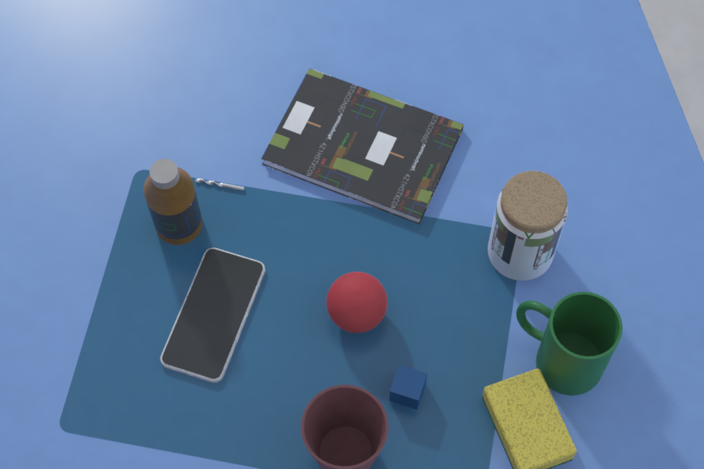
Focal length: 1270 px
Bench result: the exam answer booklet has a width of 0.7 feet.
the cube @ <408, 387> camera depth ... 4 feet.
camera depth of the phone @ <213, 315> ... 5 feet.
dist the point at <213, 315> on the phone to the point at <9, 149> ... 1 foot.
